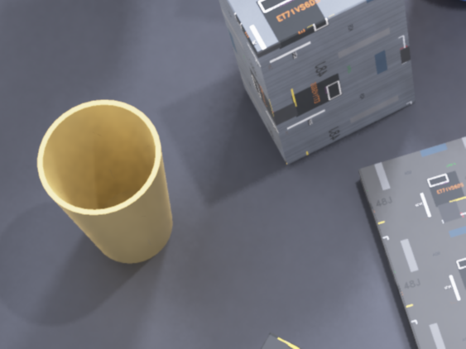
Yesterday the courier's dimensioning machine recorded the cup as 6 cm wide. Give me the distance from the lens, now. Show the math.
Physical span = 6.0 cm (from the question)
Opposite edges: (72, 218), (158, 138)
Apparent span = √((158 - 72)² + (218 - 138)²) = 117 px
Focal length ≈ 1840 px
Distance = focal length · physical span / apparent span = 1840 · 6.0 / 117 = 94.4 cm
